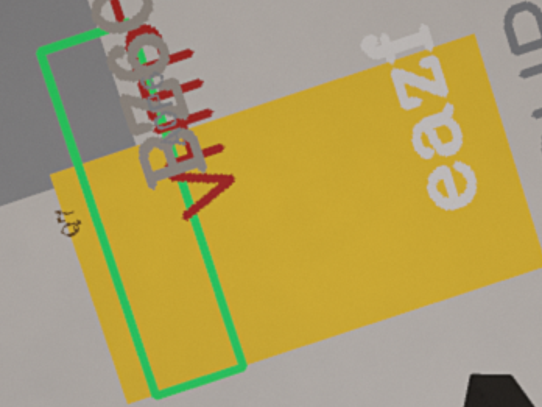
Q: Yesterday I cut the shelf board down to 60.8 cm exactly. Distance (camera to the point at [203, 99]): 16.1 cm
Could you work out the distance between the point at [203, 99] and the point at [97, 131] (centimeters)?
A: 2.3 cm
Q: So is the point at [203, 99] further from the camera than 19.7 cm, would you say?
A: no
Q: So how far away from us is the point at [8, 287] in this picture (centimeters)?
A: 15.8 cm
